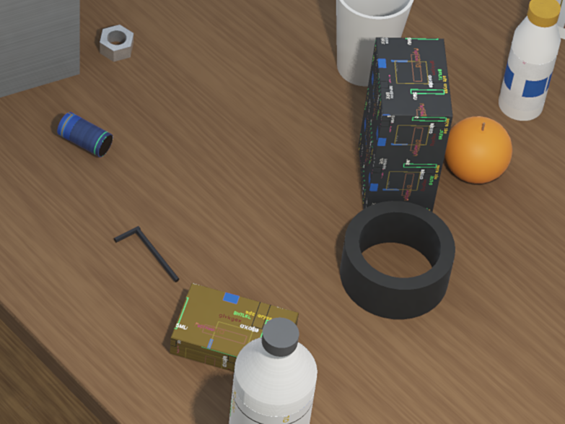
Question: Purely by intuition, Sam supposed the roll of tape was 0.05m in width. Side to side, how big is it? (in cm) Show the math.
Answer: Depth ≈ 191.1 cm
Edge pixels: (343, 251), (451, 269)
Span in the image = √((451 − 343)² + (269 − 251)²) = 109 px
Focal length ≈ 2070 px
Physical span = depth × span in the image ÷ focal length = 191.1 × 109 ÷ 2070 = 10.1 cm
